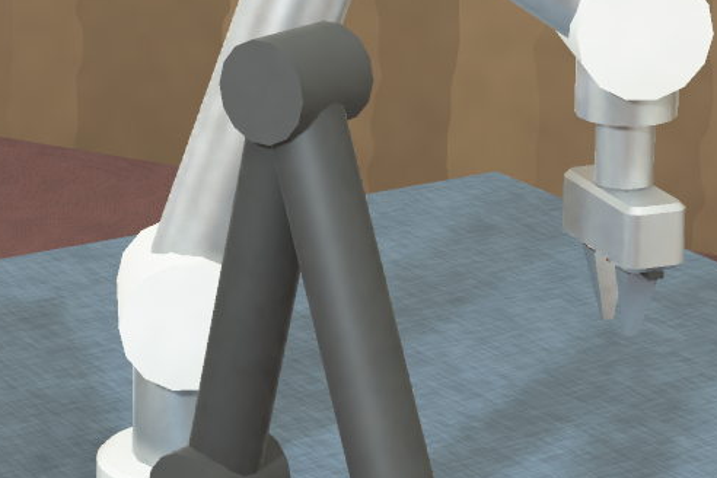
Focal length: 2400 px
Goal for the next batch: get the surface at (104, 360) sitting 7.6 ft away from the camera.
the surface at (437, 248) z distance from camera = 7.6 ft
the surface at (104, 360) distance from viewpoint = 6.6 ft
